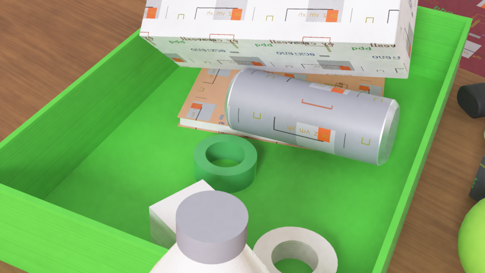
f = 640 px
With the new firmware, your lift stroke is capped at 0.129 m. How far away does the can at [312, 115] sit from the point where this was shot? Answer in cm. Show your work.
Actual size ≈ 5.2 cm
Edges: (303, 147), (318, 83)
Apparent size = sqrt((318 - 303)^2 + (147 - 83)^2) = 66 px
Distance from the camera = focal length * actual size / apparent size = 640 * 5.2 / 66 = 50.4 cm
